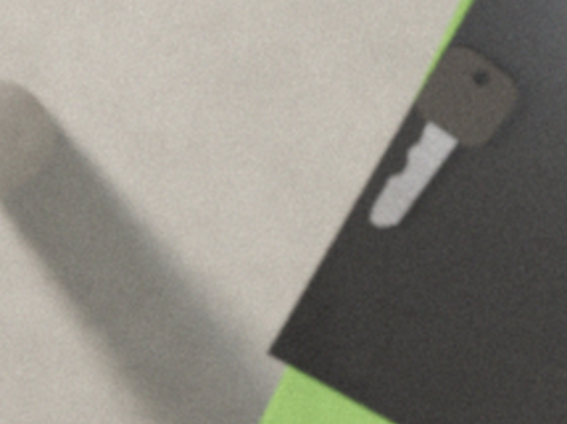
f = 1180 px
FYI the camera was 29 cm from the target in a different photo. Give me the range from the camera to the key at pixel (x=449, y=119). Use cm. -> 28.6 cm
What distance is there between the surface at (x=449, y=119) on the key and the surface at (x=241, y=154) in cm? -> 73.2 cm
